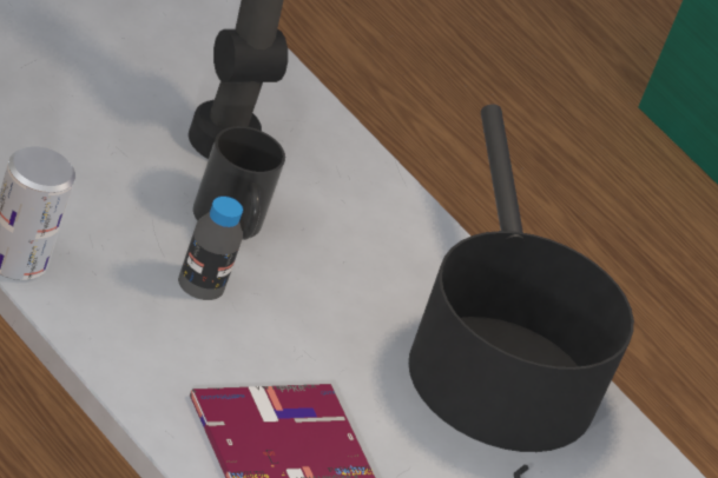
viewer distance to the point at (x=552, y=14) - 5.71 m.
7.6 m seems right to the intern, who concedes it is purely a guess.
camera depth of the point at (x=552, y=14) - 5.71 m.
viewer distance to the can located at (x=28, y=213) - 3.79 m.
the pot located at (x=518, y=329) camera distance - 4 m.
